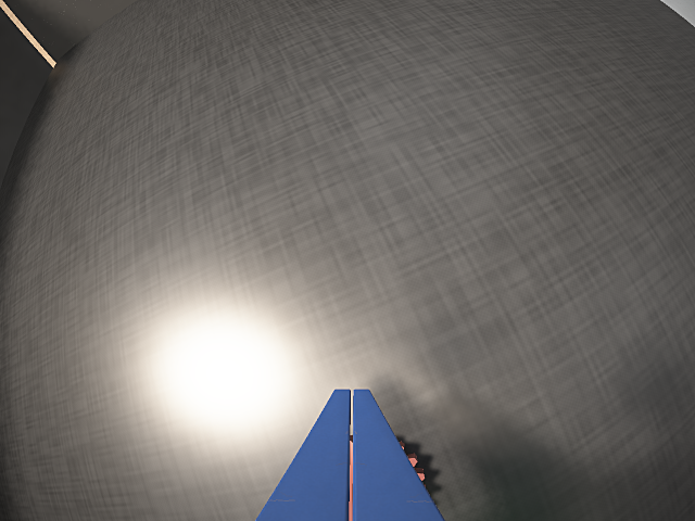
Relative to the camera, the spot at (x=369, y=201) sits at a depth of 0.204 m.
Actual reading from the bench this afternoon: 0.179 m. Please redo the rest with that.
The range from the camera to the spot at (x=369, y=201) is 0.179 m.
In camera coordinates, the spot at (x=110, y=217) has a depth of 0.22 m.
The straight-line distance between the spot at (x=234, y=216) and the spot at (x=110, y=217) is 0.12 m.
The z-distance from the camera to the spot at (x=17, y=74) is 0.399 m.
